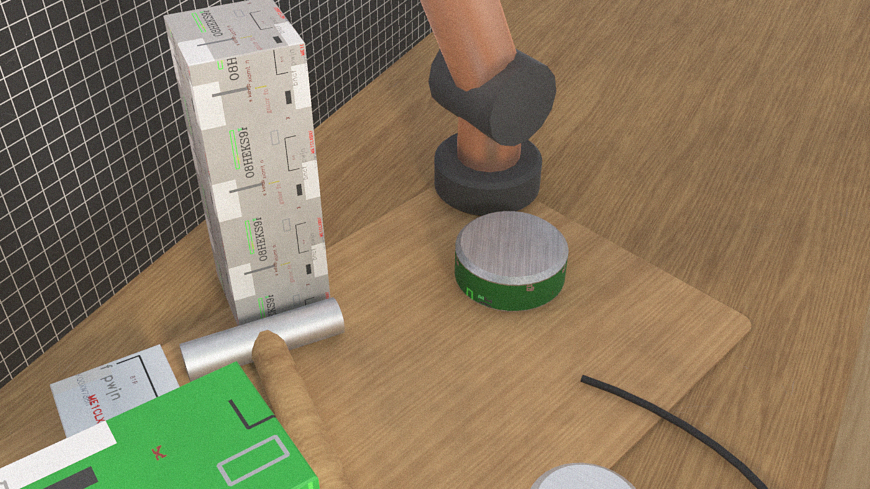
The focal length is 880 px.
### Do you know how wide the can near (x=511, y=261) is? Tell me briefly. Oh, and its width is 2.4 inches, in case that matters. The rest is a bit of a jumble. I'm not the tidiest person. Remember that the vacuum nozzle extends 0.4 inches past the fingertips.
2.4 inches wide.

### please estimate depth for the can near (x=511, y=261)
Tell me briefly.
Depth: 19 inches.

